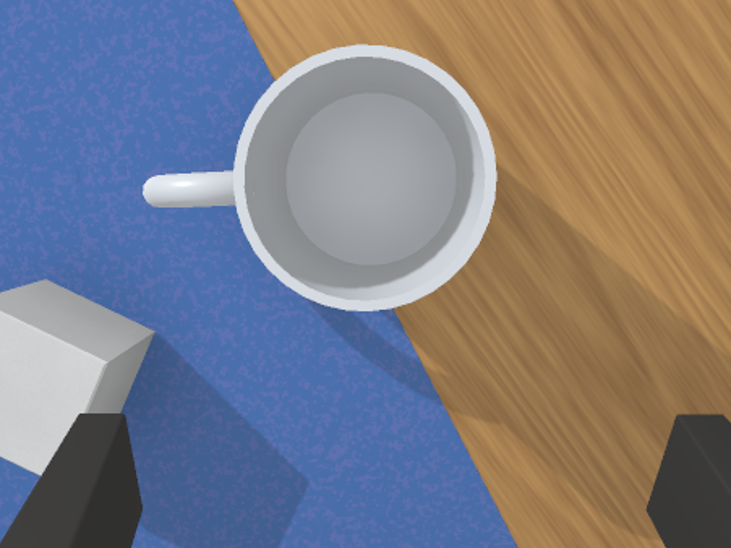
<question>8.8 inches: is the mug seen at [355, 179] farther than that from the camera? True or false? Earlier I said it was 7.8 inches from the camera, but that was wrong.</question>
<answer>True</answer>
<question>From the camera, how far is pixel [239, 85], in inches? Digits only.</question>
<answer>10.4</answer>
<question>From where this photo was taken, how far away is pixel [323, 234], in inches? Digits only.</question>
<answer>10.5</answer>
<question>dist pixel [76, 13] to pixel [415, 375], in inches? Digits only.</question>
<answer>7.6</answer>
